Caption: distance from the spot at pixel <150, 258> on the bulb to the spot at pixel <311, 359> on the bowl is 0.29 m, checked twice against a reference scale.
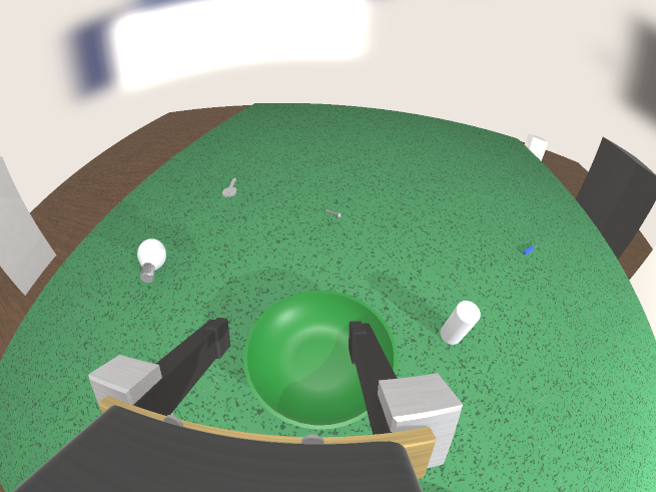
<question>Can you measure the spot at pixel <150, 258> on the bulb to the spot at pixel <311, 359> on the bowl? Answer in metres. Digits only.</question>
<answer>0.29</answer>
